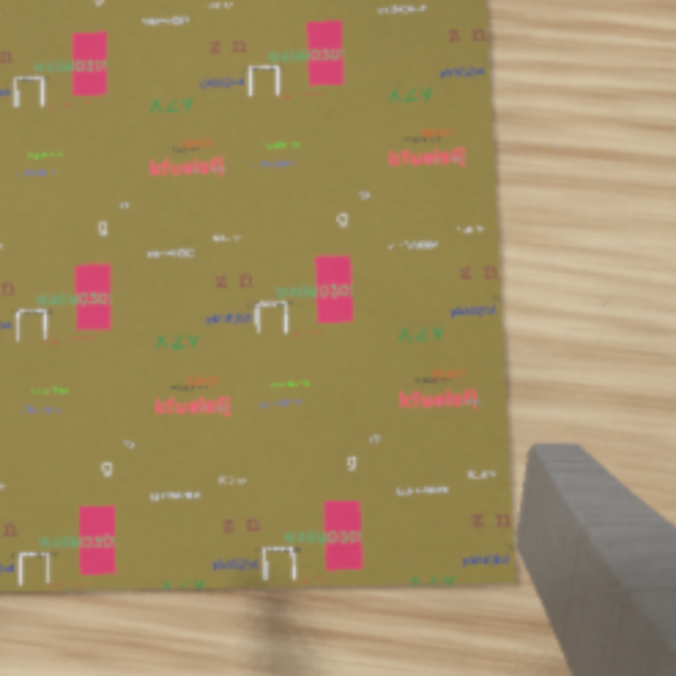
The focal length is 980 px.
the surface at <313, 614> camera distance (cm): 25.1
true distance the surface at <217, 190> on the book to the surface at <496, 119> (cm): 7.7
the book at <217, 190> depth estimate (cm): 24.6
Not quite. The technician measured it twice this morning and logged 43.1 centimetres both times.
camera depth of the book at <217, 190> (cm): 43.1
